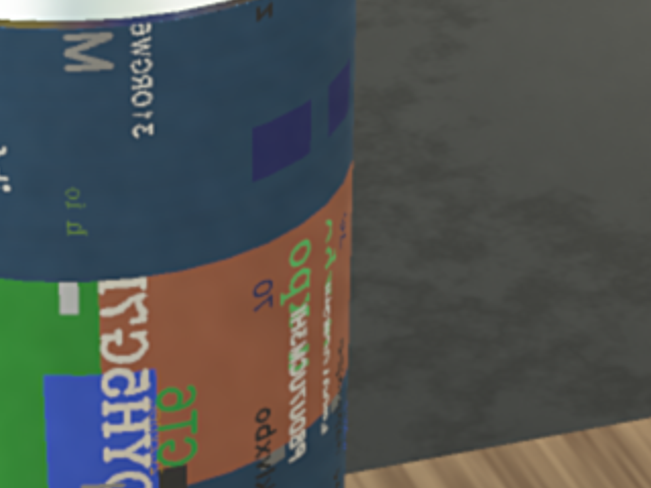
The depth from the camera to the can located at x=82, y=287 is 31 cm.
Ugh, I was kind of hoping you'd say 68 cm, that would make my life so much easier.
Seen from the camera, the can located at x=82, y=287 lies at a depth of 31 cm.
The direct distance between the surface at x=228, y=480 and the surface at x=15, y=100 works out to 6 cm.
